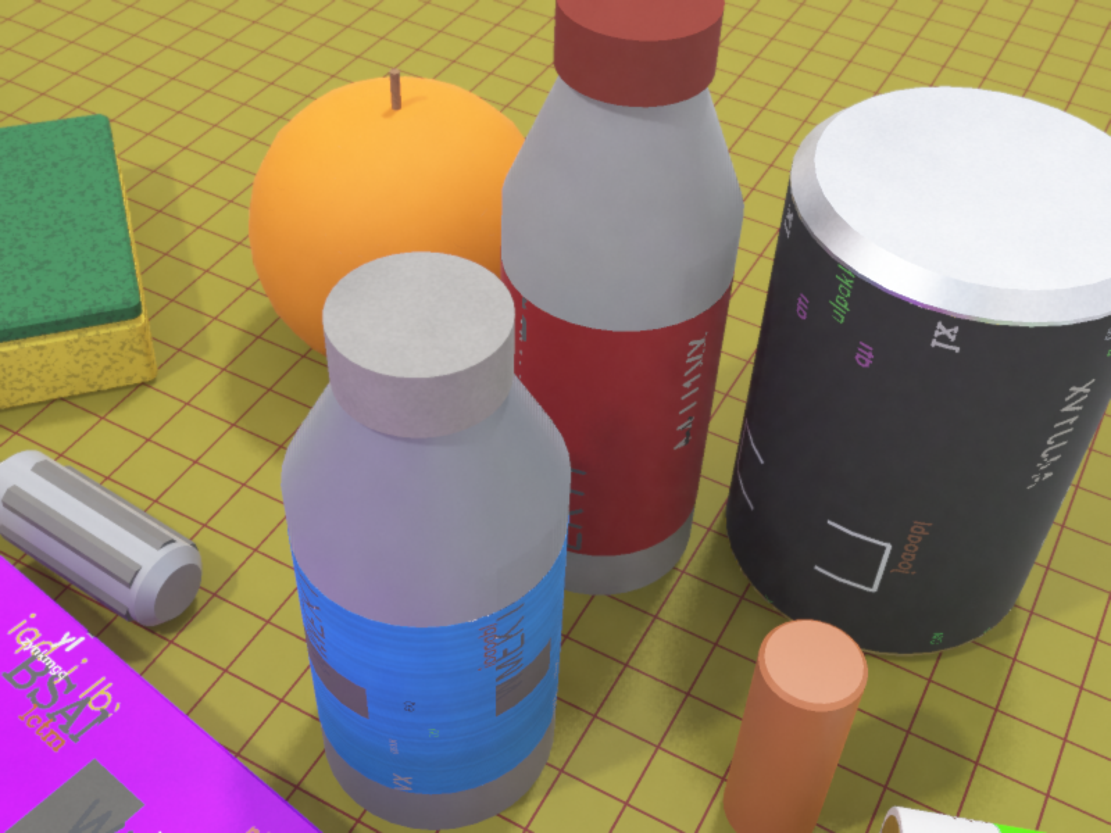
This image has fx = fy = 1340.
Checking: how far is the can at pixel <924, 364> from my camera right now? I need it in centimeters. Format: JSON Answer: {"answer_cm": 24.6}
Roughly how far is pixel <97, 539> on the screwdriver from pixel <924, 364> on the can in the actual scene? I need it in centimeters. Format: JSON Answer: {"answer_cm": 18.4}
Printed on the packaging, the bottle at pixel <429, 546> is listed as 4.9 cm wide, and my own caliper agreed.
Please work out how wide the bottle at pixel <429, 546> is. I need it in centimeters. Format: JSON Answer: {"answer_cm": 4.9}
